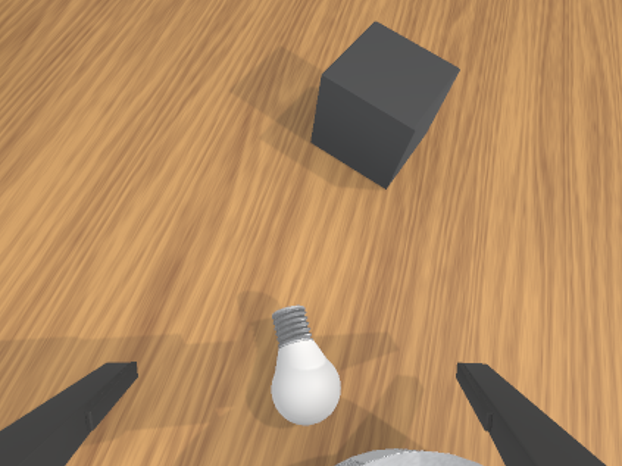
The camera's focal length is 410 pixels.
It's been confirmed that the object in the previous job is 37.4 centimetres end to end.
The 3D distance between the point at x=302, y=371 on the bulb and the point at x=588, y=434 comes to 10.9 centimetres.
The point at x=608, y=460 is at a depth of 13.7 centimetres.
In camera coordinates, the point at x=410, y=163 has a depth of 18.7 centimetres.
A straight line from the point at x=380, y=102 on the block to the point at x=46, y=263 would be 13.2 centimetres long.
